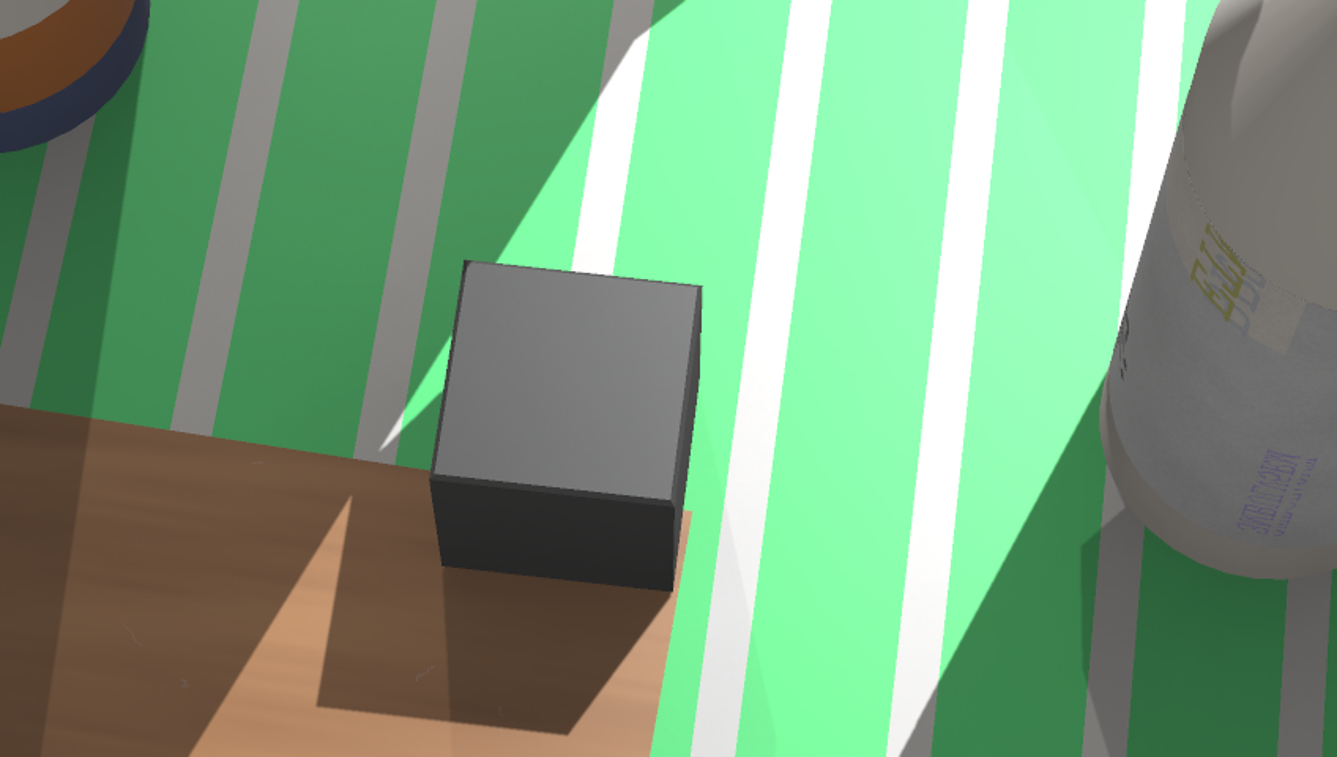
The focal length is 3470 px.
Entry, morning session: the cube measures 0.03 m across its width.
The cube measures 0.03 m across.
